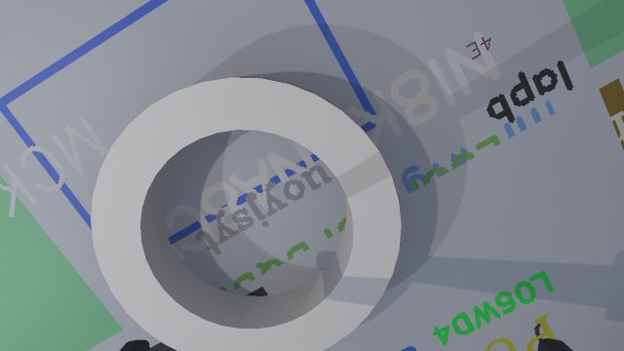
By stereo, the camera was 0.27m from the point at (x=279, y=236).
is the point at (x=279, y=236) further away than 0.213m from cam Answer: Yes
